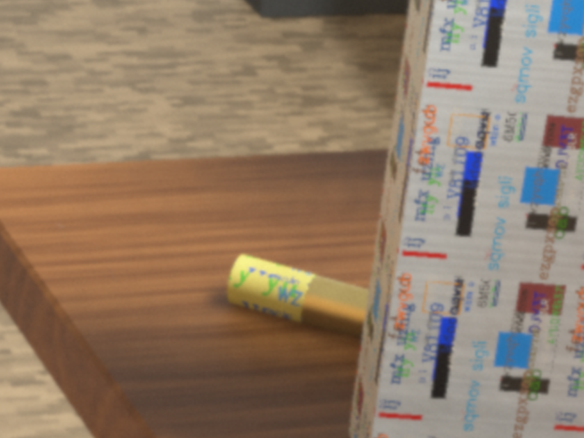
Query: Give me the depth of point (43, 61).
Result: 3773 millimeters.
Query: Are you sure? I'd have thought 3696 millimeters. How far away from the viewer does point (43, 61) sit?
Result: 3773 millimeters.
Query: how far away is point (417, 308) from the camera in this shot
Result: 1180 millimeters.
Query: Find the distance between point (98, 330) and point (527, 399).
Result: 183 millimeters.
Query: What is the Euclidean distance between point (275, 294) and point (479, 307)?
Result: 155 millimeters.
